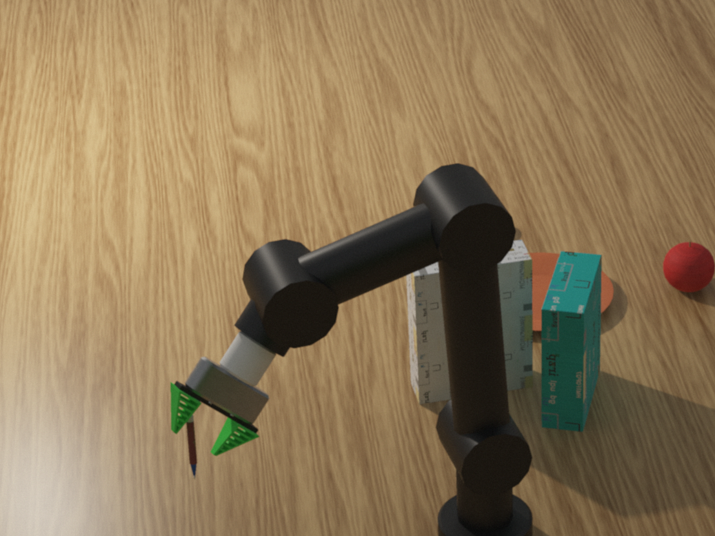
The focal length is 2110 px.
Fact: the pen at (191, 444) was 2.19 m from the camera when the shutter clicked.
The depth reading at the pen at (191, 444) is 2.19 m.
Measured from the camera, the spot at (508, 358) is 2.59 m away.
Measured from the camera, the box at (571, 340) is 2.47 m away.
